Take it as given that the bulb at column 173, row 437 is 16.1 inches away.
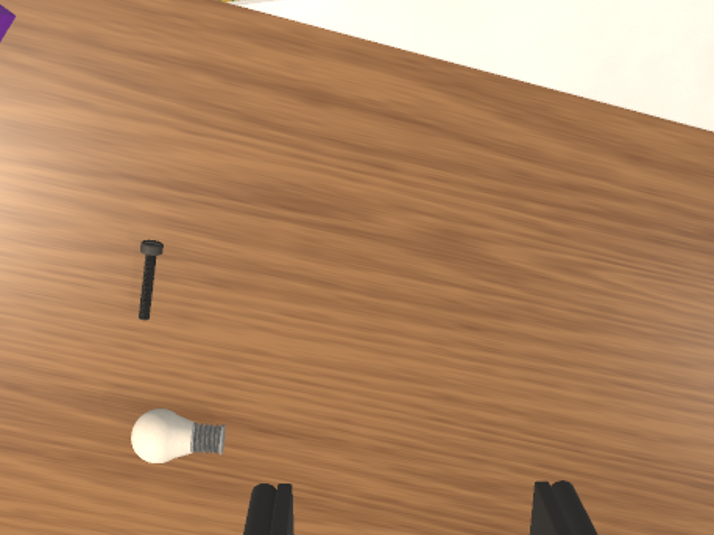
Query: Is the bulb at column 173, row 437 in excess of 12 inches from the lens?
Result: Yes
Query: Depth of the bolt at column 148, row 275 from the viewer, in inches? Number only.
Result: 15.6
